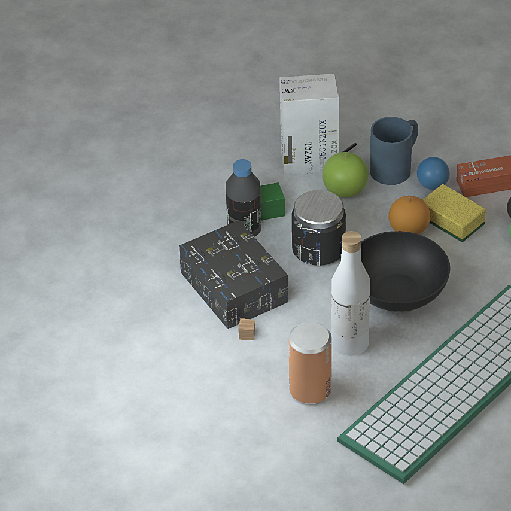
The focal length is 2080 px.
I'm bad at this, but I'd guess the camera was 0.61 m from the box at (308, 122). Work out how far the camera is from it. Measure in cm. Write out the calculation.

Physical size ≈ 9.8 cm
Opposite edges: (281, 124), (338, 123)
Size in the image = √((338 - 281)² + (124 - 123)²) = 57 px
Depth = focal length × physical size / size in the image = 2080 × 9.8 / 57 = 357.6 cm
